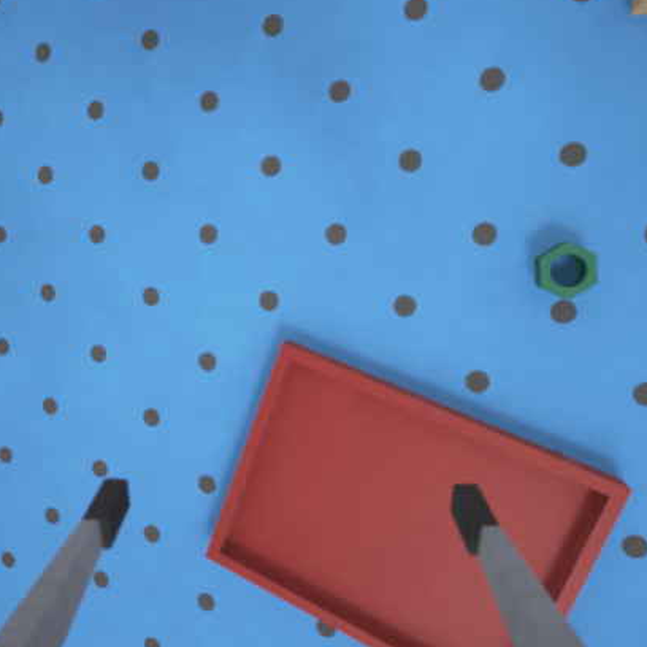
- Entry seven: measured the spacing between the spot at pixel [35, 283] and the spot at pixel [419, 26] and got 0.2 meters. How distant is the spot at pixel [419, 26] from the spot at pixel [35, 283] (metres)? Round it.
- The answer is 0.2 meters.
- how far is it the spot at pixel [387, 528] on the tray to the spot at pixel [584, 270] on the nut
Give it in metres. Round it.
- 0.12 meters
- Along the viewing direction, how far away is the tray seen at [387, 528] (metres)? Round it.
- The depth is 0.2 meters.
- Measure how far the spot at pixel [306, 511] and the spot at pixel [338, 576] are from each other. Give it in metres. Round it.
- Straight line: 0.03 meters.
